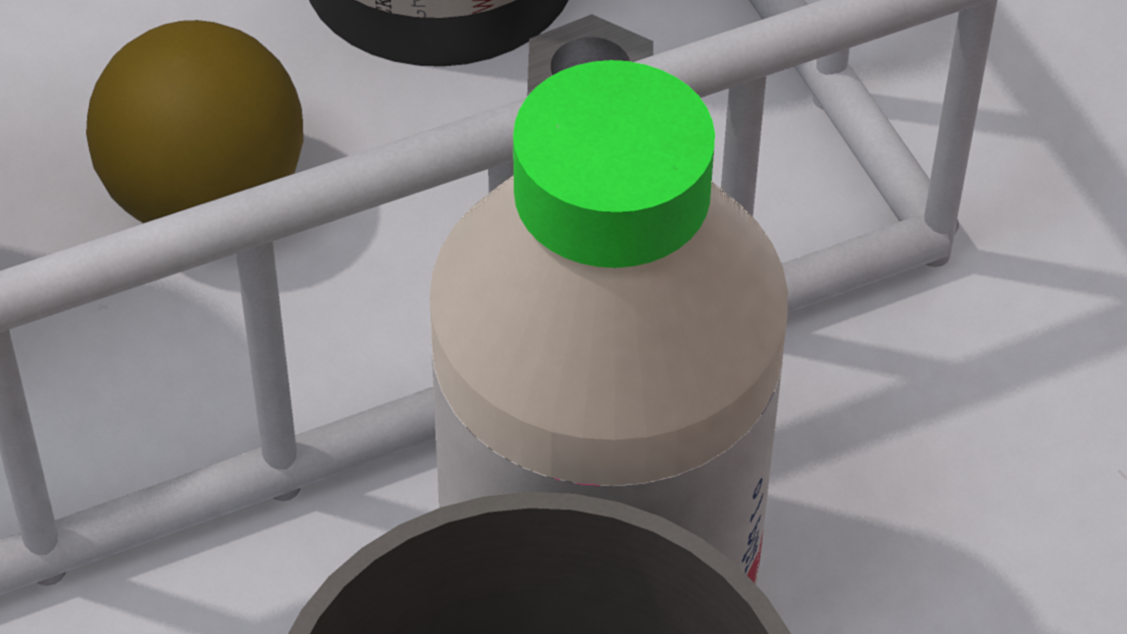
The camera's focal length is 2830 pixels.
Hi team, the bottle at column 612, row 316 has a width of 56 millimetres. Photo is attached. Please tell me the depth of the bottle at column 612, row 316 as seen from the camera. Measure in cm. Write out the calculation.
Actual span = 5.6 cm (from the question)
Edges: (430, 293), (785, 333)
Span in the image = √((785 − 430)² + (333 − 293)²) = 357 px
Depth = focal length × actual span ÷ span in the image = 2830 × 5.6 ÷ 357 = 44.4 cm
